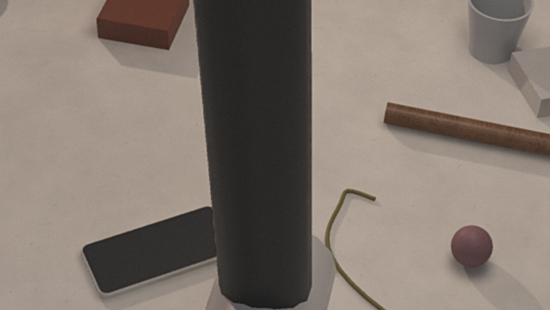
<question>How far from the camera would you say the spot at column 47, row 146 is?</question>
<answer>Close to 129.5 centimeters.</answer>
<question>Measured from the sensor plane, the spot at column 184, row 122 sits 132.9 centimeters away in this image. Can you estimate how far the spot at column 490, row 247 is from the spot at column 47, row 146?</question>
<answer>It comes to 49.8 centimeters.</answer>
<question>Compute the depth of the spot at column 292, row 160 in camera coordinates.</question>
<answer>It's 85 centimeters away.</answer>
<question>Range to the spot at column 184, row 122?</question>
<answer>The stated value is 132.9 centimeters.</answer>
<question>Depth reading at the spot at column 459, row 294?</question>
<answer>The depth is 116.7 centimeters.</answer>
